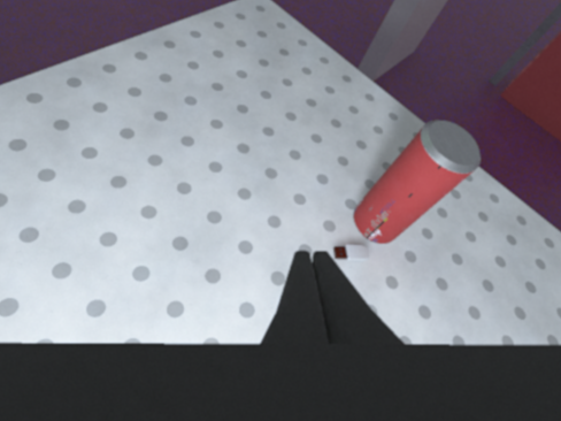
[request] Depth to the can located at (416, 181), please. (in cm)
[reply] In camera coordinates, the can located at (416, 181) has a depth of 31.3 cm.
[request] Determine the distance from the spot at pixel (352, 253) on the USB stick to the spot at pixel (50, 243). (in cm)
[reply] A string stretched from the spot at pixel (352, 253) on the USB stick to the spot at pixel (50, 243) would measure 26.3 cm.
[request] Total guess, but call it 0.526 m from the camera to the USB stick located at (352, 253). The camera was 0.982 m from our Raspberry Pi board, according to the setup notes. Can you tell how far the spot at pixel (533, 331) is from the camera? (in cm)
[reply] The range from the camera to the spot at pixel (533, 331) is 39.7 cm.
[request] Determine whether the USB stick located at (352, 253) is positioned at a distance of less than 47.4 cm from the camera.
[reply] Yes.
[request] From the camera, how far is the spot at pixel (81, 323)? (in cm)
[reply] The distance between the lens and the spot at pixel (81, 323) is 28.7 cm.
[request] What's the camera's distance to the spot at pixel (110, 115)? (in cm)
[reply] Measured from the camera, the spot at pixel (110, 115) is 39 cm away.
